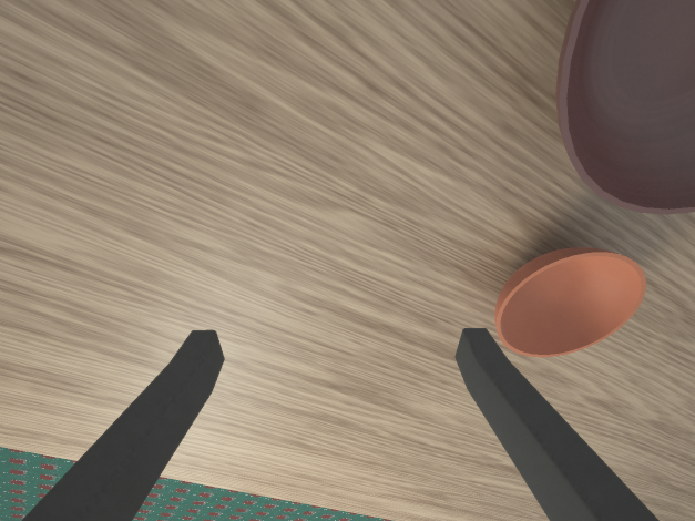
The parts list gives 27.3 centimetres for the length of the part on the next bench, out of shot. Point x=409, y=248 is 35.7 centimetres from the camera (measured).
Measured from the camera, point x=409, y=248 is 35.7 centimetres away.
